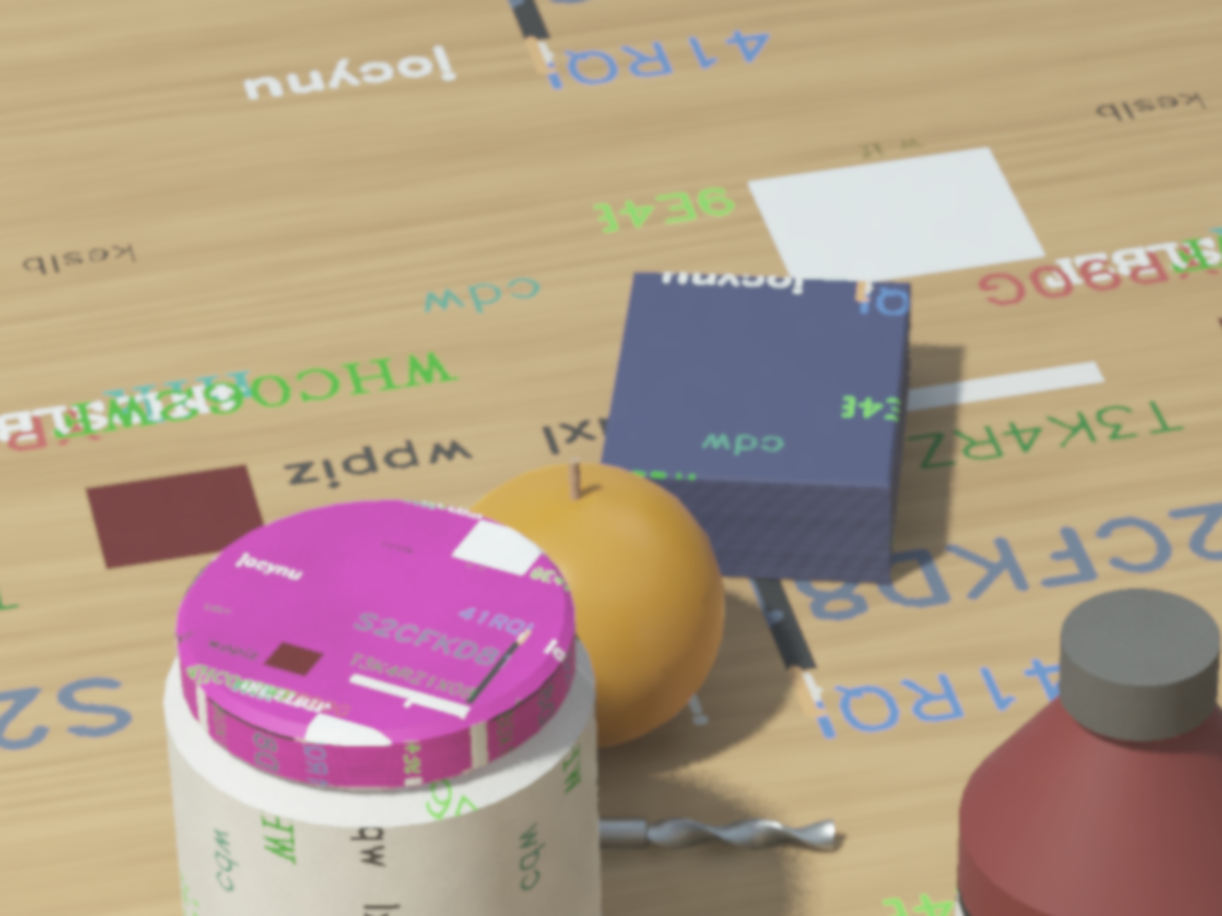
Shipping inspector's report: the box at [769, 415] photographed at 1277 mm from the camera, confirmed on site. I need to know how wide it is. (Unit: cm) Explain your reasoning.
Distance from the camera: about 127.7 cm, as given
Edge pixels: (608, 420), (903, 433)
Span in pixels = sqrt((903 - 608)^2 + (433 - 420)^2) = 295 px
Focal length: about 5480 px
True span = distance from the camera * span in pixels / focal length = 127.7 * 295 / 5480 = 6.9 cm
